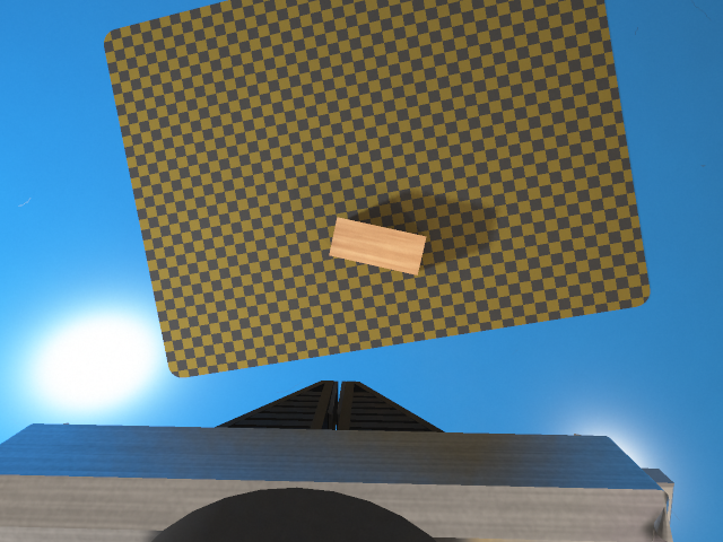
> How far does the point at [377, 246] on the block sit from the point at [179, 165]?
Approximately 18.7 centimetres.
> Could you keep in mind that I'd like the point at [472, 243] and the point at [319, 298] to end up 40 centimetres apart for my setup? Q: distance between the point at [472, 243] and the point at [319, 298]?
Approximately 13.1 centimetres.
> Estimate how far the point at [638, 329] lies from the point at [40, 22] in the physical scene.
Approximately 54.9 centimetres.
